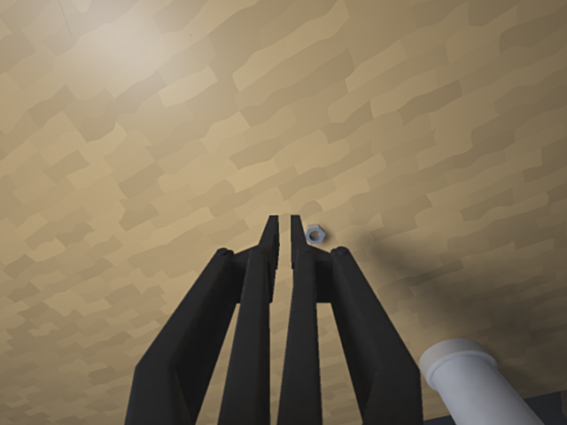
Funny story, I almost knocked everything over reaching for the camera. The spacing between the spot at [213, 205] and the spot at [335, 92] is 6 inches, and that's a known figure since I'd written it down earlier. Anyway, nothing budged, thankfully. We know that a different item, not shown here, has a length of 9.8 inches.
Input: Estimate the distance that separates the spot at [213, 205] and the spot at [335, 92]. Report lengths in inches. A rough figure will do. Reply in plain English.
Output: Taking depth into account, the spot at [213, 205] and the spot at [335, 92] are 6 inches apart.
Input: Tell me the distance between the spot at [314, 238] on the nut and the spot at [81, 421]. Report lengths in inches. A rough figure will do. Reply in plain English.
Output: A straight line from the spot at [314, 238] on the nut to the spot at [81, 421] would be 21 inches long.
